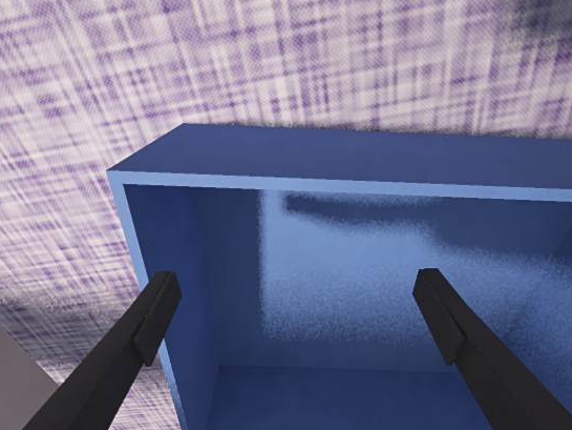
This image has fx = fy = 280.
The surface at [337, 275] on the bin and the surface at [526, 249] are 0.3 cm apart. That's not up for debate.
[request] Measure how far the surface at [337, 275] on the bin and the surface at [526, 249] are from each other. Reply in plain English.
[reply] It looks closer to 14.3 cm, so I'd double-check that 0.3 cm.
